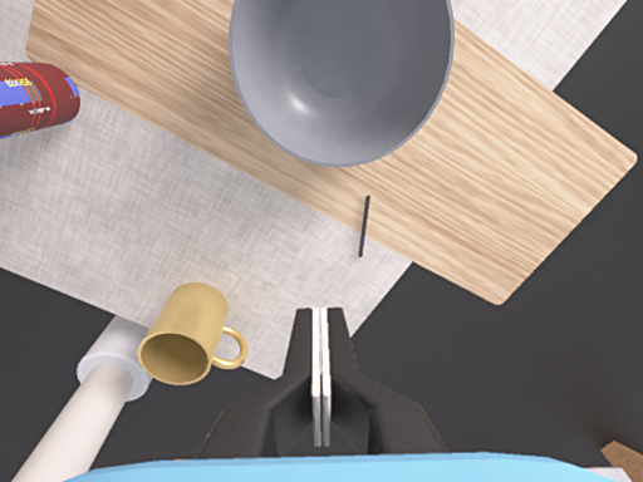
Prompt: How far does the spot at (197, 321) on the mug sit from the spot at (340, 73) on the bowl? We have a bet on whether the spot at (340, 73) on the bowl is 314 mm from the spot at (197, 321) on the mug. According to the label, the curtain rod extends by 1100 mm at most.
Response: Somewhere around 285 mm.

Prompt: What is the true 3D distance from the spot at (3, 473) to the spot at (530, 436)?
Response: About 2715 mm.

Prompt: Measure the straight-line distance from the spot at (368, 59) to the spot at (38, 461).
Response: approx 488 mm

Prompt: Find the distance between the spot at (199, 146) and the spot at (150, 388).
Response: I get 1608 mm.

